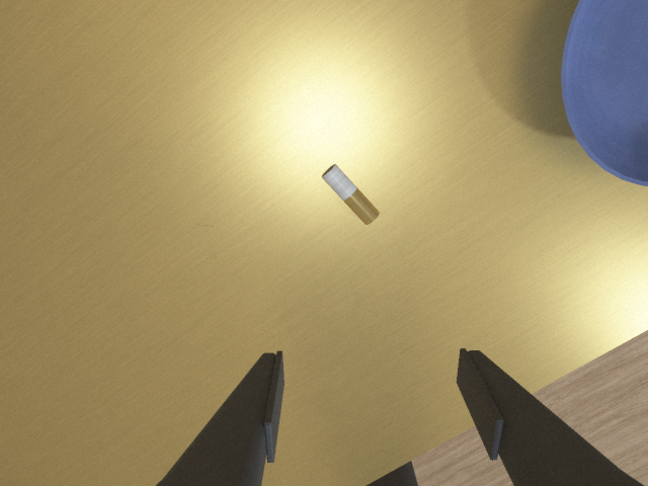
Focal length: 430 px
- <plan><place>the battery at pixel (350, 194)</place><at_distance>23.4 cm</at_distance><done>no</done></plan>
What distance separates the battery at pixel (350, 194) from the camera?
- 30.9 cm
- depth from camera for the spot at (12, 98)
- 29.5 cm
